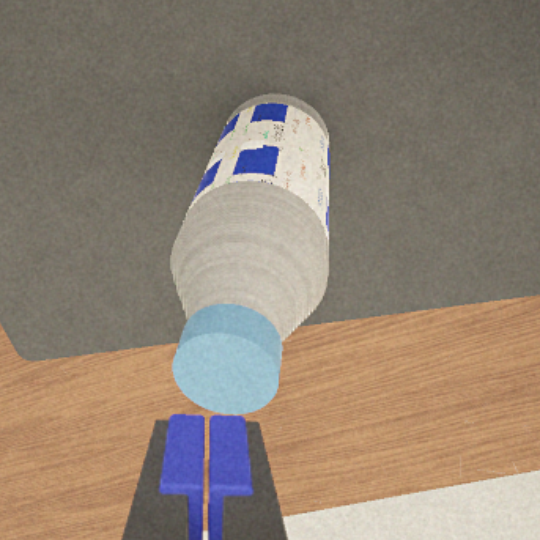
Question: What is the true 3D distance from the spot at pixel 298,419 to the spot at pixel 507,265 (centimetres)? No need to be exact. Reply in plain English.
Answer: The Euclidean distance from the spot at pixel 298,419 to the spot at pixel 507,265 measures 17 centimeters.

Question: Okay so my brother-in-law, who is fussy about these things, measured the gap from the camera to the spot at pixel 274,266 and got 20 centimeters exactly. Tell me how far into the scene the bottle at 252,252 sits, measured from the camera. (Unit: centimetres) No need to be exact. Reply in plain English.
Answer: Along the camera's viewing axis, the bottle at 252,252 is 20 centimeters out.

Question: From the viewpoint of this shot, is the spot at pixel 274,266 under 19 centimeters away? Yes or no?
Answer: No.

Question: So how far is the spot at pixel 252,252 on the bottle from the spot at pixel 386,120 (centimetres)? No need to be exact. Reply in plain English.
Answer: The distance from the spot at pixel 252,252 on the bottle to the spot at pixel 386,120 is 15 centimeters.

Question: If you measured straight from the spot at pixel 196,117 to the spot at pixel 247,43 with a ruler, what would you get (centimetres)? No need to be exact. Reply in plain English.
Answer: Measured in 3D, the distance from the spot at pixel 196,117 to the spot at pixel 247,43 is 5 centimeters.

